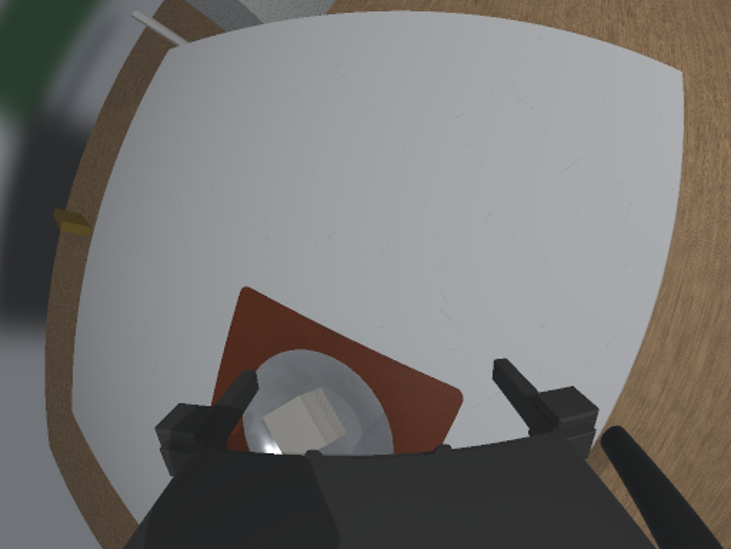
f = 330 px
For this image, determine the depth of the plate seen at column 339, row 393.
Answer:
approx. 30.7cm
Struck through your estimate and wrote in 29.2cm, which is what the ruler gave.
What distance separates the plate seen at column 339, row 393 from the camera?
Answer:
29.2cm
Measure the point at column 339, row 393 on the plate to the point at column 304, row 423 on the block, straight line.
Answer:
approx. 4.4cm
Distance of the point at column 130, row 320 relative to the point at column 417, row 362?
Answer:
approx. 49.7cm
